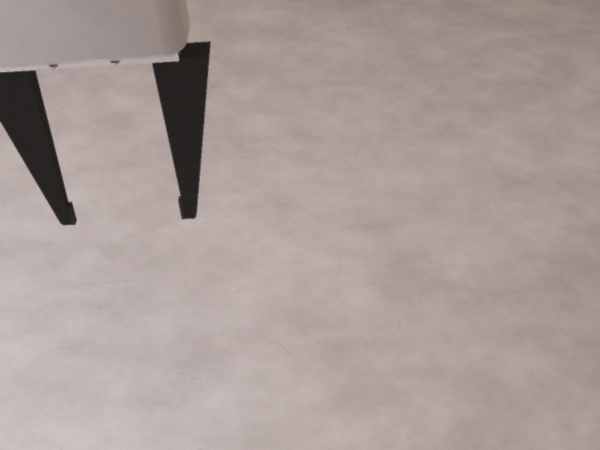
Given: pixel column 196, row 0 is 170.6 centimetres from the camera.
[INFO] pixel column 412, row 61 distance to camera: 156.2 centimetres.
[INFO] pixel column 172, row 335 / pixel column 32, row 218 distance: 22.4 centimetres.
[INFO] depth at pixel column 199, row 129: 78.5 centimetres.
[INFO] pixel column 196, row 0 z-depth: 170.6 centimetres.
